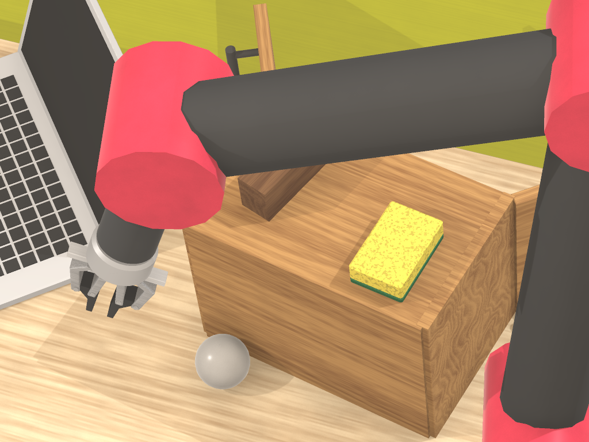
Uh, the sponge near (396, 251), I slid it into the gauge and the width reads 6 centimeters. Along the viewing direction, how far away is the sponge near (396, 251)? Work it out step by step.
Physical size ≈ 6.0 cm (from the question)
Edge pixels: (369, 234), (423, 268)
Size in the image = √((423 − 369)² + (268 − 234)²) = 64 px
Focal length ≈ 2280 px
Depth = focal length × physical size / size in the image = 2280 × 6.0 / 64 = 213.8 cm
